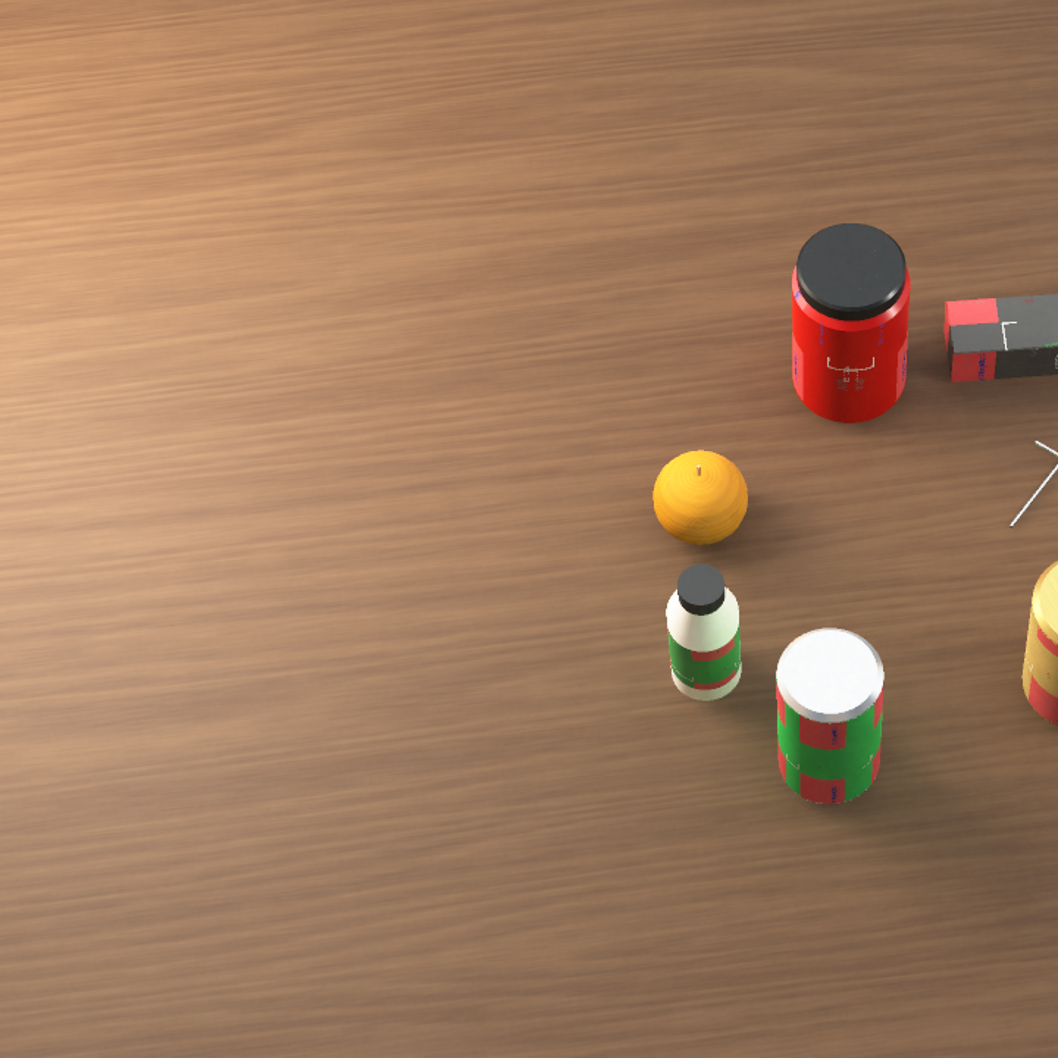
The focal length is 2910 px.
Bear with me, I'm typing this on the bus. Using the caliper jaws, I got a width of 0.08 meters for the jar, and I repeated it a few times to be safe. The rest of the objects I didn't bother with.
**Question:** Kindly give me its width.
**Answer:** 0.08 meters

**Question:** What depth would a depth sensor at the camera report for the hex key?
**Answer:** 2.09 meters

